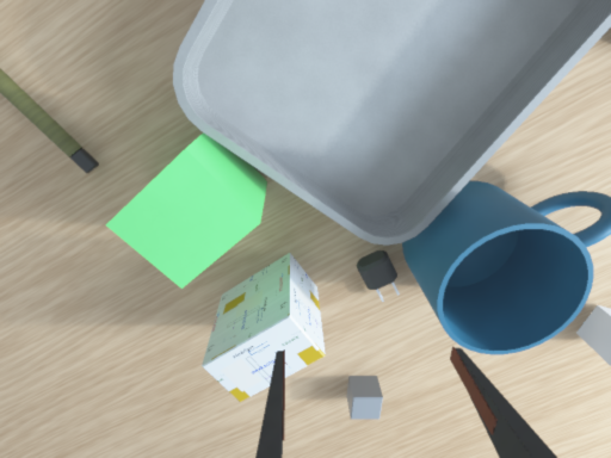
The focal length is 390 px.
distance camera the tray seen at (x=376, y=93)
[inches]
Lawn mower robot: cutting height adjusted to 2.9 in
9.5 in.
